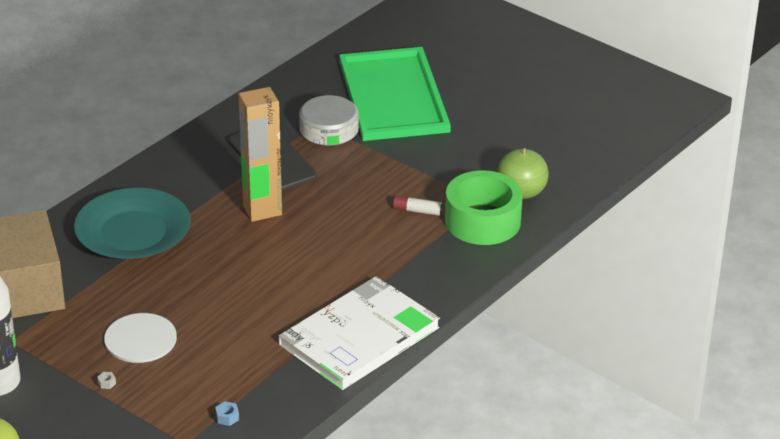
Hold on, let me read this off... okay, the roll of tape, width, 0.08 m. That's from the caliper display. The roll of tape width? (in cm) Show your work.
Real size: about 8.0 cm (given)
So the width is 8.0 cm.
